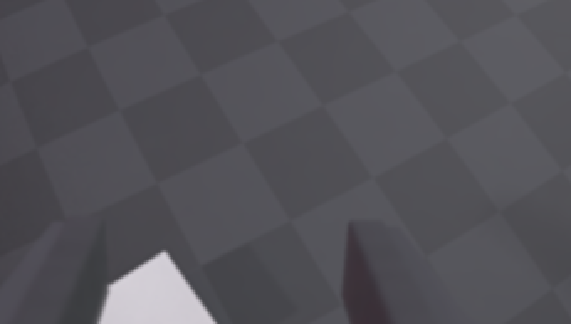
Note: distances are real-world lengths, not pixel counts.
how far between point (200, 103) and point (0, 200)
It's about 0.097 m.
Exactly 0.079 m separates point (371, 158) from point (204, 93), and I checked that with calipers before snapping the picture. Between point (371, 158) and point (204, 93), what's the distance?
Straight line: 0.079 m.
